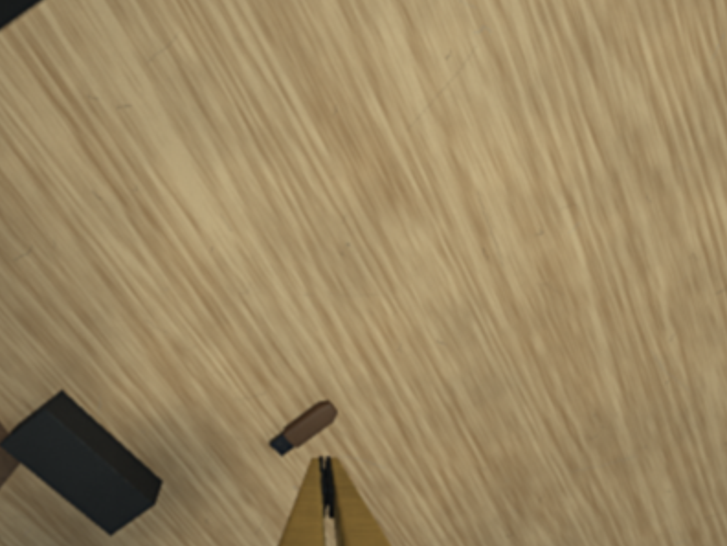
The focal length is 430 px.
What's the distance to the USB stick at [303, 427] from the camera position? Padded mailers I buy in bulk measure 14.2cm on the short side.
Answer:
25.5cm
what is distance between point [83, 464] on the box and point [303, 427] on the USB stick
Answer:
12.7cm
